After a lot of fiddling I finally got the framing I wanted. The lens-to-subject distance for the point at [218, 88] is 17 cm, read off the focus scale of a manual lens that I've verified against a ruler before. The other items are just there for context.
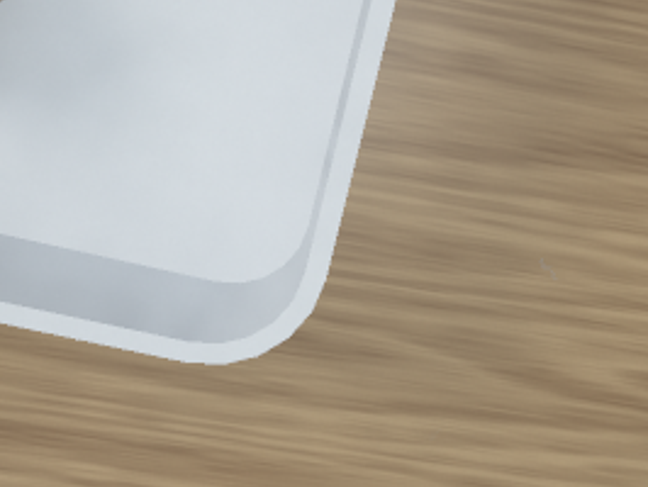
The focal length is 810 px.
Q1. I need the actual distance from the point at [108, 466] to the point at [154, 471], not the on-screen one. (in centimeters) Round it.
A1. It comes to 1 cm.

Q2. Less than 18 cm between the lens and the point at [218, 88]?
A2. Yes

